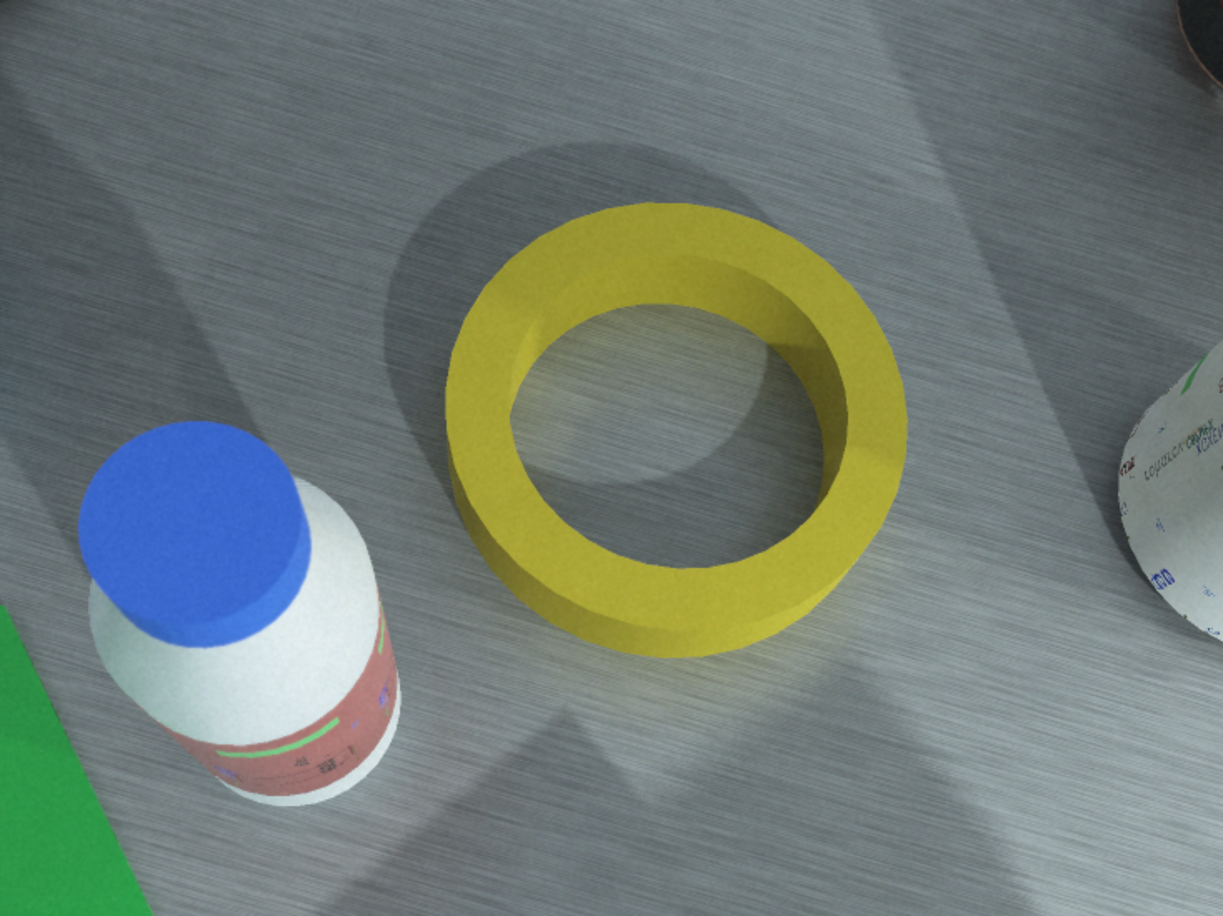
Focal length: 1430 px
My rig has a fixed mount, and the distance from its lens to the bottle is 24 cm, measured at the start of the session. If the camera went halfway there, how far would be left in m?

0.12 metres

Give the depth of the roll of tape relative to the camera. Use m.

0.415 metres

